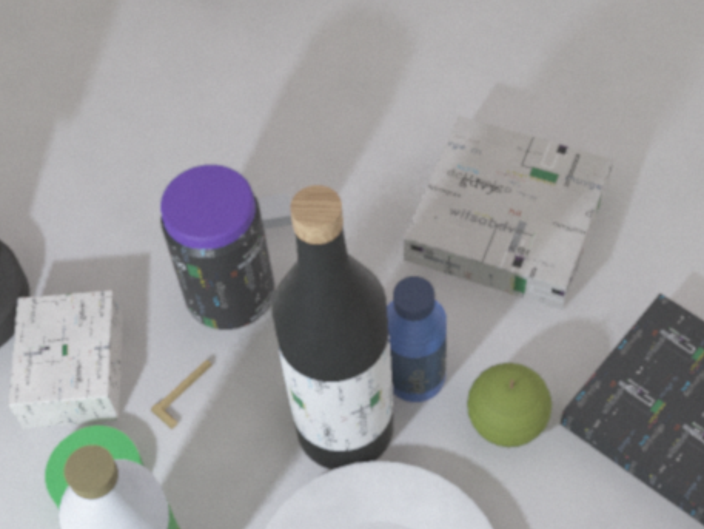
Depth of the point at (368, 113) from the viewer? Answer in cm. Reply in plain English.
Maybe 115.8 cm.

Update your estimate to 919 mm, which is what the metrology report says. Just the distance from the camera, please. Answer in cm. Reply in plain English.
The answer is 91.9 cm.

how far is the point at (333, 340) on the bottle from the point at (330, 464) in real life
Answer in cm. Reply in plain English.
15 cm

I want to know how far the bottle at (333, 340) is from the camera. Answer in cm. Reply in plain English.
The camera is 64.3 cm from the bottle at (333, 340).

